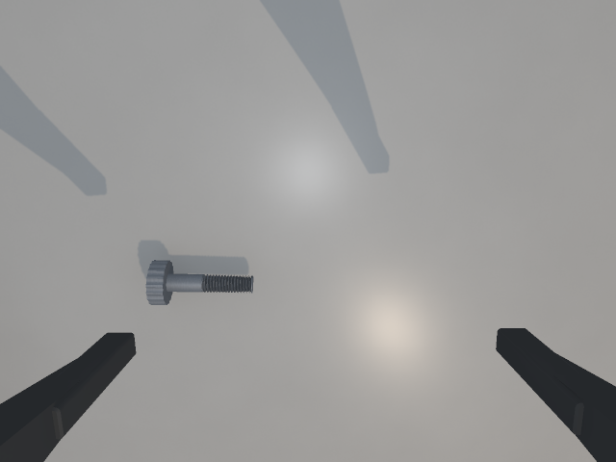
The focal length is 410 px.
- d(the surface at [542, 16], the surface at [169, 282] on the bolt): 0.193m
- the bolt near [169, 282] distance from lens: 0.173m
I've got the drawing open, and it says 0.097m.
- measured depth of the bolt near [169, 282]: 0.097m
